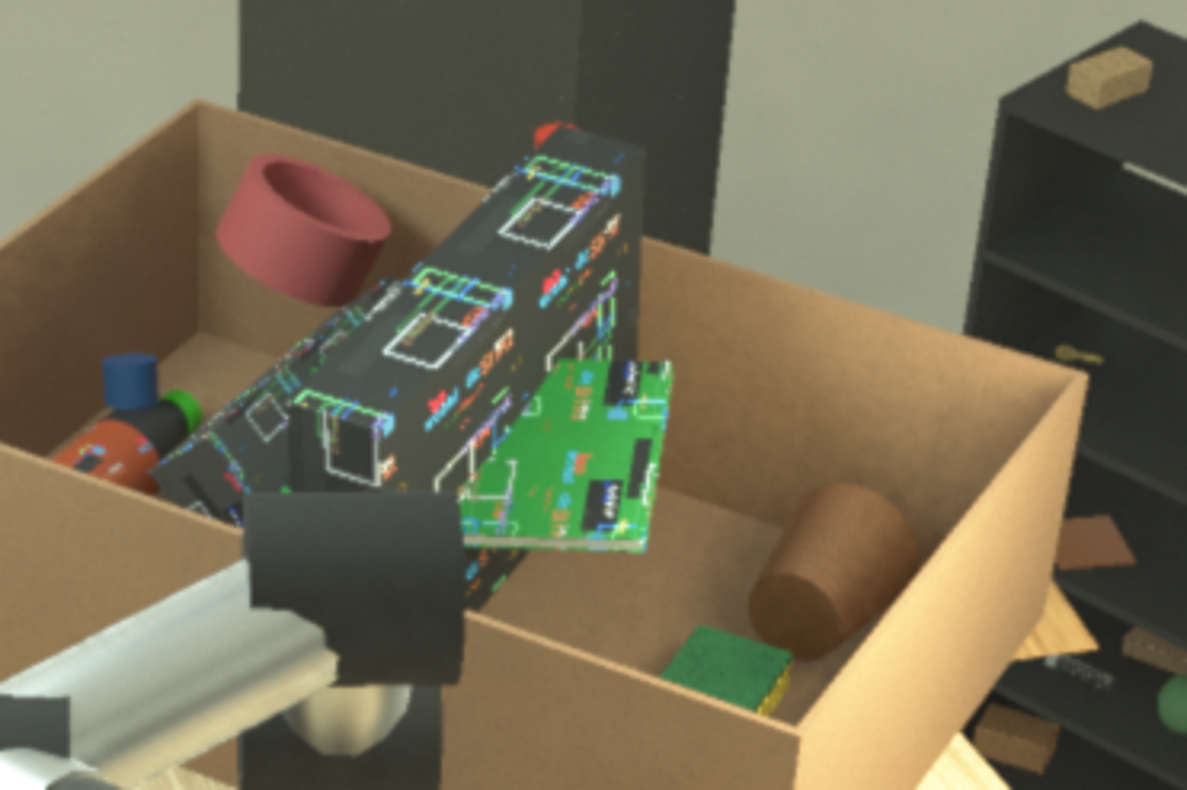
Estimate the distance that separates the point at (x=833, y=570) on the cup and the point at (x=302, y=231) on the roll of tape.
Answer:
1.2 ft
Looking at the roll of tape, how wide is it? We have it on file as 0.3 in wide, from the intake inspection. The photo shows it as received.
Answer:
0.3 in can't be right. It looks like about 0.3 ft.
